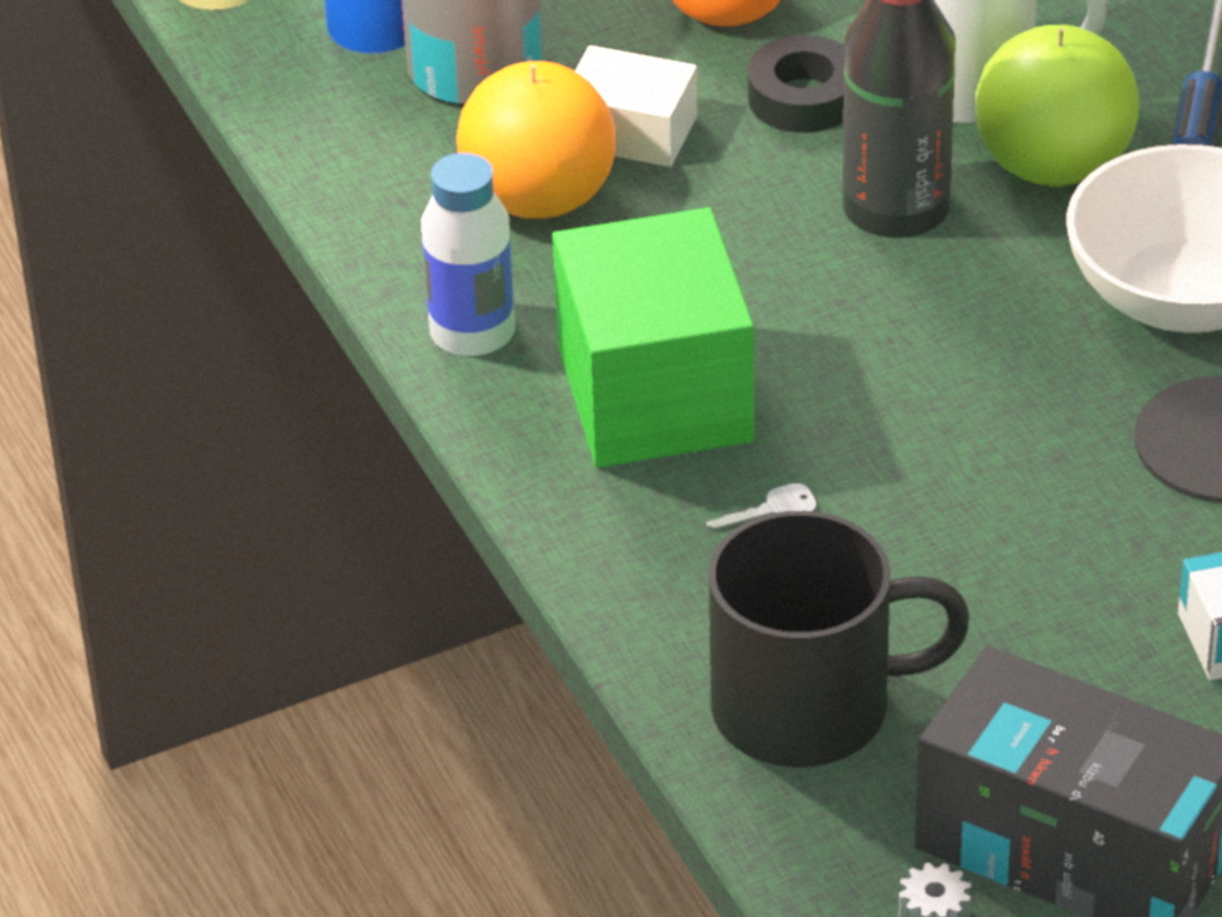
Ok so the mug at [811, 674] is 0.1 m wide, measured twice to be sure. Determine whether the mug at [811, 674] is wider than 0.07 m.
Yes
